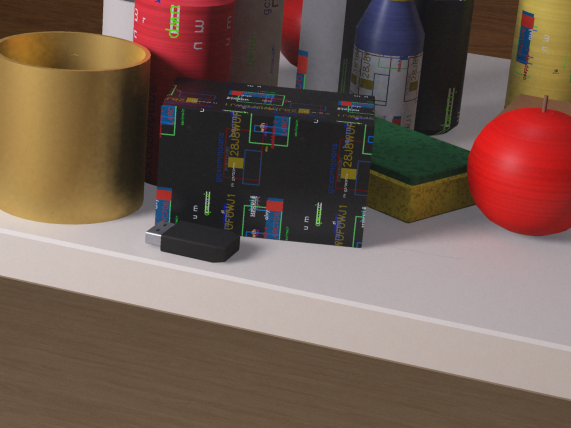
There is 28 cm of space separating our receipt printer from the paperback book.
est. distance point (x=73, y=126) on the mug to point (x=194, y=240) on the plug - 9.5 cm
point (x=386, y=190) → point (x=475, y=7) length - 338.1 cm
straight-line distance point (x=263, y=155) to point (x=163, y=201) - 6.5 cm
